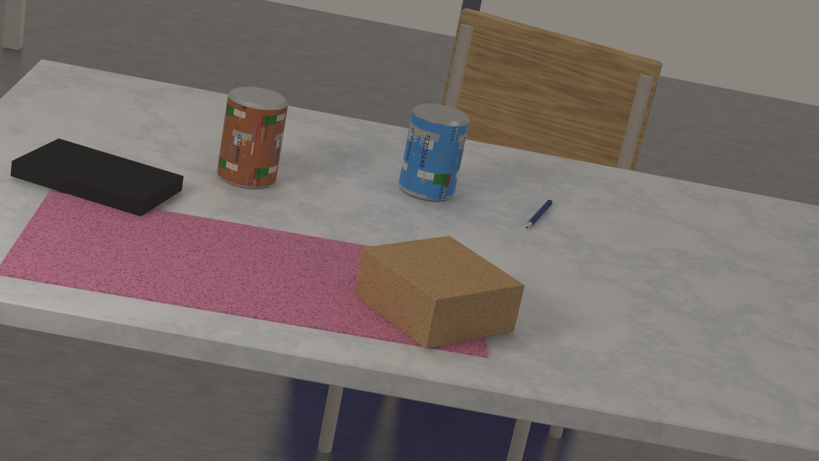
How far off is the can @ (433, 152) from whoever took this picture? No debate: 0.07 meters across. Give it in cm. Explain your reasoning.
Actual size ≈ 7.0 cm (given)
Edges: (405, 147), (461, 158)
Size in the image = sqrt((461 - 405)^2 + (158 - 147)^2) = 57 px
Focal length ≈ 1440 px
Depth = focal length * actual size / size in the image = 1440 * 7.0 / 57 = 176.8 cm
